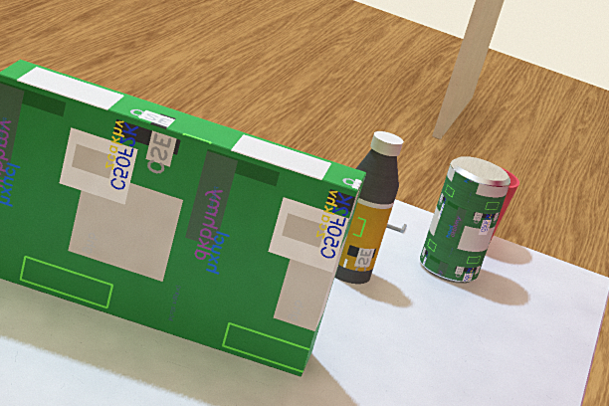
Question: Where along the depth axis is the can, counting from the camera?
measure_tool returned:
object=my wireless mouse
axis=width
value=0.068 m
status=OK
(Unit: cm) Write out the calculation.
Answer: Real size ≈ 6.4 cm
Endpoints: (435, 210), (492, 229)
Size in pixels = √((492 − 435)² + (229 − 210)²) = 60 px
Focal length ≈ 1400 px
Distance = focal length × real size ÷ size in pixels = 1400 × 6.4 ÷ 60 = 149.3 cm
